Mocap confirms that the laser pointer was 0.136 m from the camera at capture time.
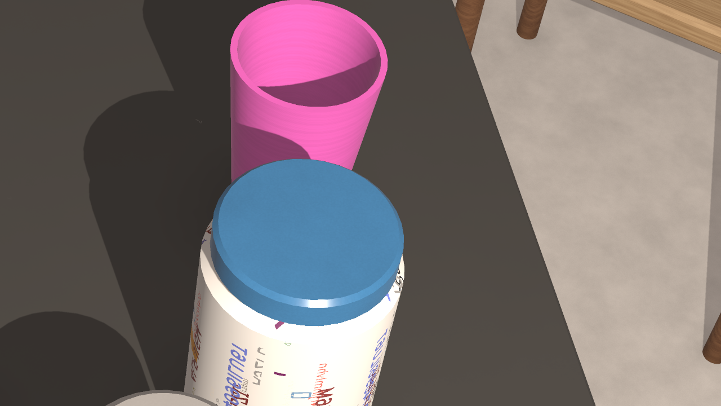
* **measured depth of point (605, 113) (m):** 2.271
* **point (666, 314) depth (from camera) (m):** 2.069
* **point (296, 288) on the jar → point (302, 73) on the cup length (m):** 0.202
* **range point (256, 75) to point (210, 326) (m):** 0.174
